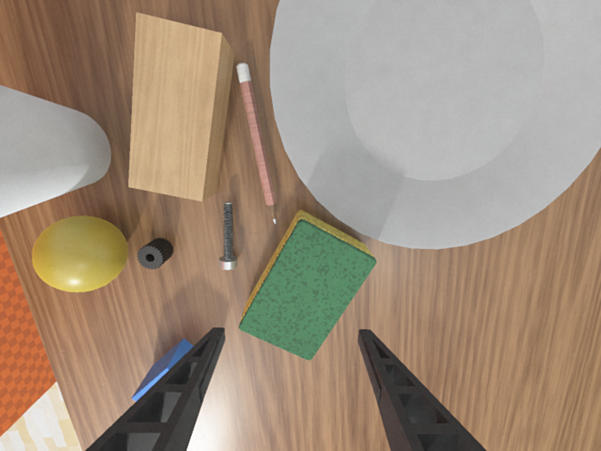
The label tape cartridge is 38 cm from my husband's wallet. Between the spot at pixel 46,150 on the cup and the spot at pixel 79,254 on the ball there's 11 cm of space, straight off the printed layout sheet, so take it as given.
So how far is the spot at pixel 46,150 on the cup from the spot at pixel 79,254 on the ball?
The segment joining the spot at pixel 46,150 on the cup and the spot at pixel 79,254 on the ball has a length of 11 cm.
